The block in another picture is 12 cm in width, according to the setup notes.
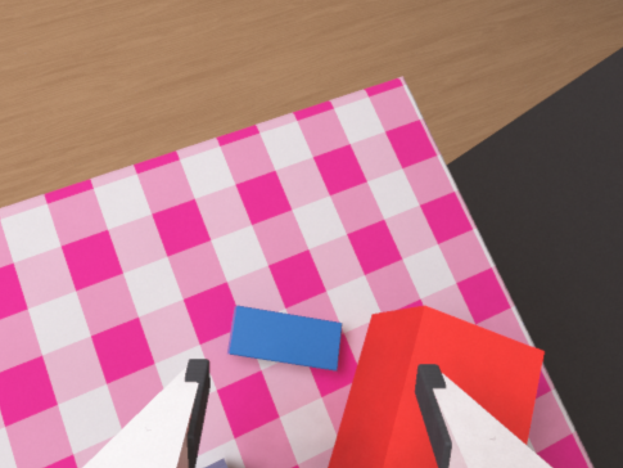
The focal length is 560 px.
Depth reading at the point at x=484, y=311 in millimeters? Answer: 303
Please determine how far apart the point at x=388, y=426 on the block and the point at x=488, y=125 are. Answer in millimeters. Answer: 1076
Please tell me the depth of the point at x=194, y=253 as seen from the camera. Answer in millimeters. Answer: 274
